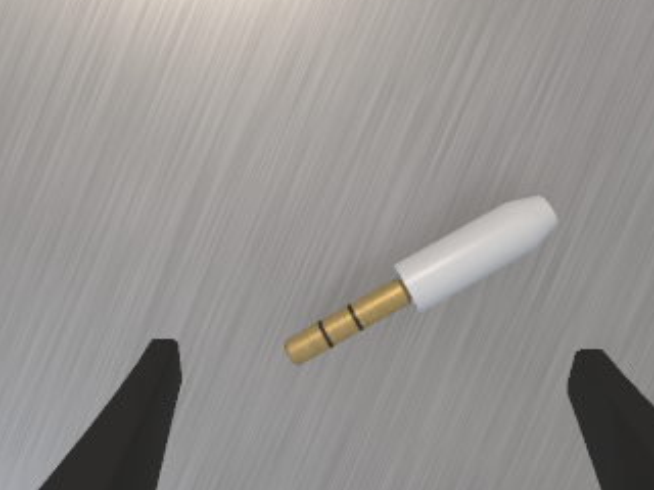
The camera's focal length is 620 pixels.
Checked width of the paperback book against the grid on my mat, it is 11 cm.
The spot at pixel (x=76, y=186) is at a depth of 14 cm.
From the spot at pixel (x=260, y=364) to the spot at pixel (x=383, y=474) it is 3.9 cm.
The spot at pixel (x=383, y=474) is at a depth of 15.3 cm.
